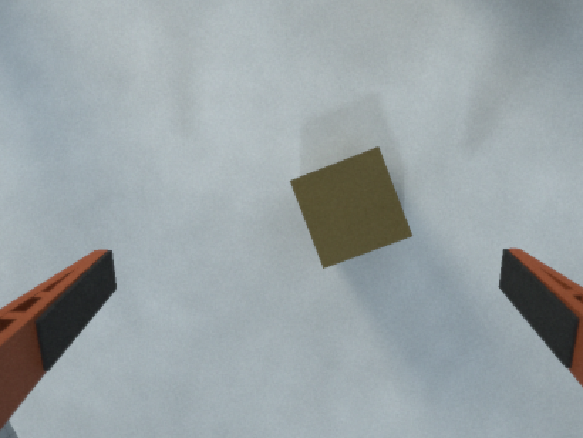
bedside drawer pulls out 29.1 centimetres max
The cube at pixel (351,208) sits 15.7 centimetres from the camera.
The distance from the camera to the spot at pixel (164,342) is 20.6 centimetres.
